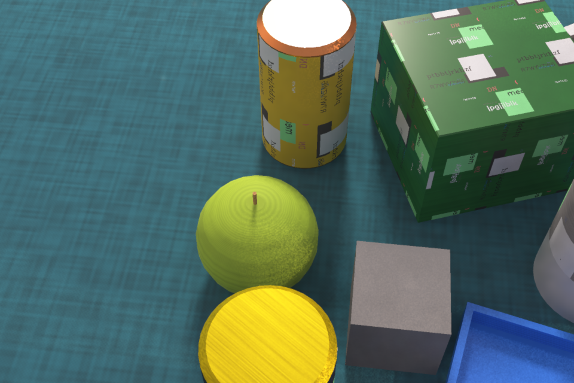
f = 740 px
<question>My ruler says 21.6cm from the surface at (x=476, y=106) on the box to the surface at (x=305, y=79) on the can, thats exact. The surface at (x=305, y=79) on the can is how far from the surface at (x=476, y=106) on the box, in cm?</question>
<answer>21.6cm</answer>
